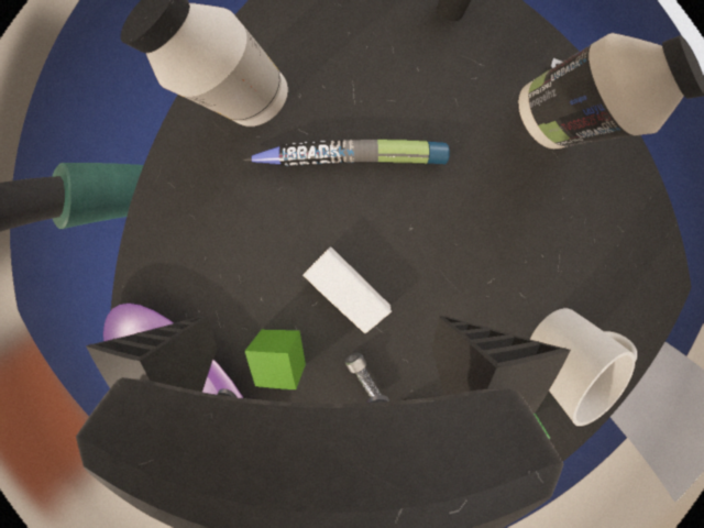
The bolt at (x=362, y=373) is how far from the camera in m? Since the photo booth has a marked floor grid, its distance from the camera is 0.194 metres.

0.194 metres from the camera.

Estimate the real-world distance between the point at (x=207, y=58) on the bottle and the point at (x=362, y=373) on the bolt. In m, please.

Straight line: 0.224 metres.

